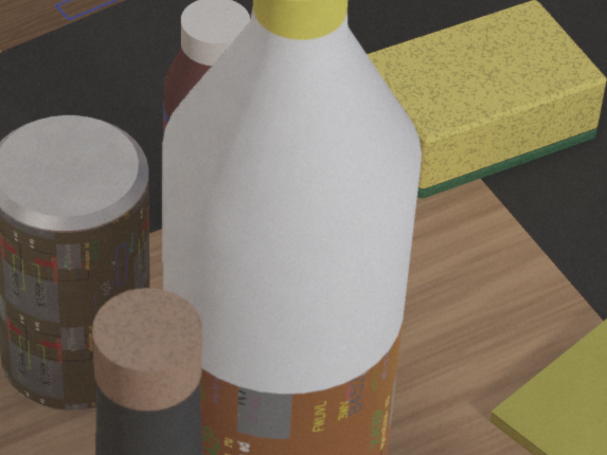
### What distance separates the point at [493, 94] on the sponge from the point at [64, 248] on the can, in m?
0.263 metres

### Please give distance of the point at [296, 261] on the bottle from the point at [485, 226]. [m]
0.337 metres

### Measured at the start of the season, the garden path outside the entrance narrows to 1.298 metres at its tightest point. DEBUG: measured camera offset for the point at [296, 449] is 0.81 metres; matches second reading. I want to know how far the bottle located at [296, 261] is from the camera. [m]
0.737 metres

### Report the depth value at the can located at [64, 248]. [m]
0.894 metres

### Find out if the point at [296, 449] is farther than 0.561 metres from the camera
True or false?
true

